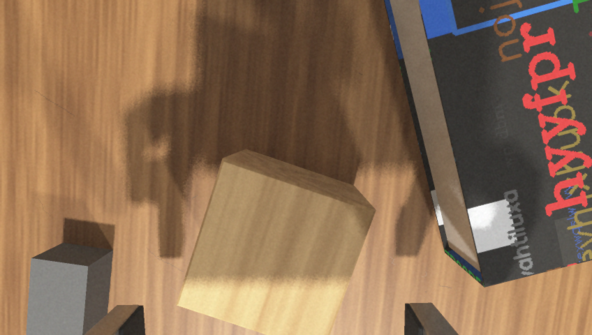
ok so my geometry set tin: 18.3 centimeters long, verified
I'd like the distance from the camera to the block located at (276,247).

10.8 centimeters

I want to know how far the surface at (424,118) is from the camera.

14.1 centimeters

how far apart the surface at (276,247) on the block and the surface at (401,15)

9.4 centimeters

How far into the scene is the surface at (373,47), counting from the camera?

14.7 centimeters

